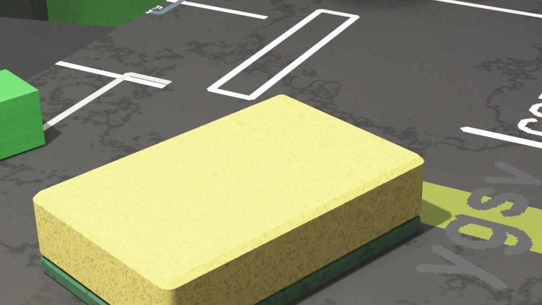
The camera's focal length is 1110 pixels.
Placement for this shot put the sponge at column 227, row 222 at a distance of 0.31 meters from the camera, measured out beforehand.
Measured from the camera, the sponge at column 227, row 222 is 0.31 meters away.
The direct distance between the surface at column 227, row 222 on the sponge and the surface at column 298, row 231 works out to 0.02 meters.
